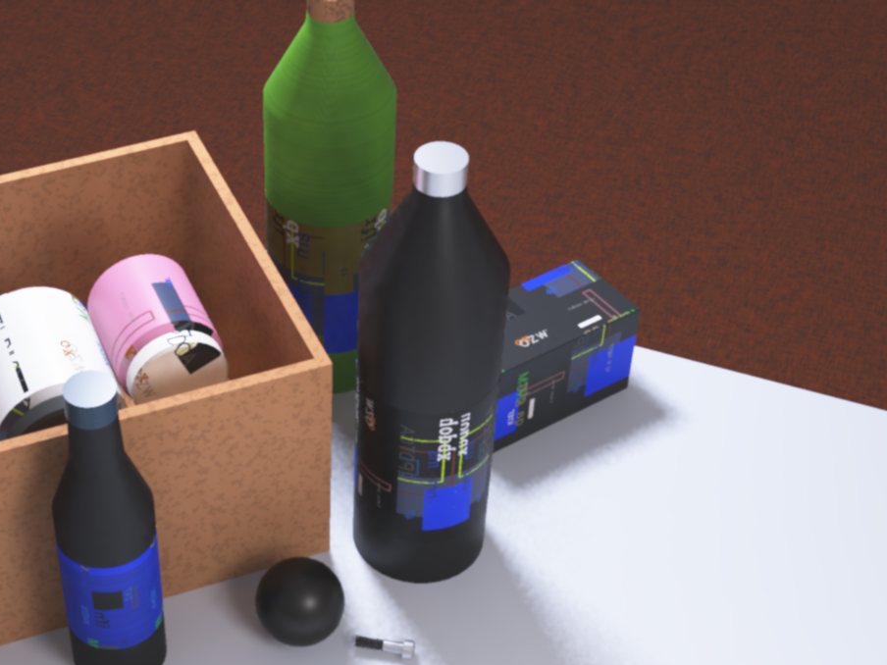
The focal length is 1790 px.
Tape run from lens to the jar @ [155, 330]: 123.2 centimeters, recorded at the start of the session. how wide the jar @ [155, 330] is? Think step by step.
Depth = 123.2 cm, as given
Edges: (106, 352), (202, 308)
Size in pixels = √((202 − 106)² + (352 − 308)²) = 106 px
Actual size = depth × size in pixels ÷ focal length = 123.2 × 106 ÷ 1790 = 7.3 cm
